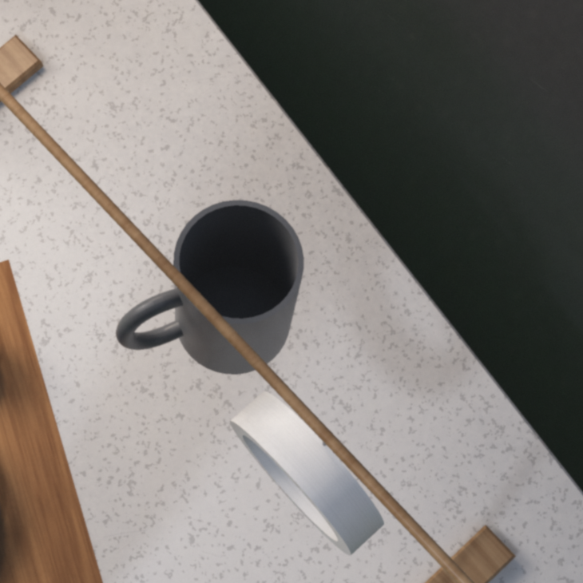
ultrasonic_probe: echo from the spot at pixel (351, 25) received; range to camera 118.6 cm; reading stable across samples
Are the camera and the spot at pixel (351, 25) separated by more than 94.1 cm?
Yes.
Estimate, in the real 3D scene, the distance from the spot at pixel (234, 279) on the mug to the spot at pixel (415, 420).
Approx. 21.4 cm.
